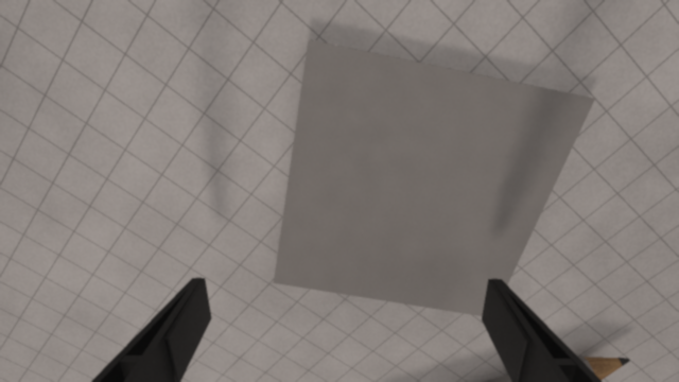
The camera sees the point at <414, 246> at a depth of 109 mm.
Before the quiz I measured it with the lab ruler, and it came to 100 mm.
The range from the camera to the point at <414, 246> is 100 mm.
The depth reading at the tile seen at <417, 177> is 92 mm.
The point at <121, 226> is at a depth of 101 mm.
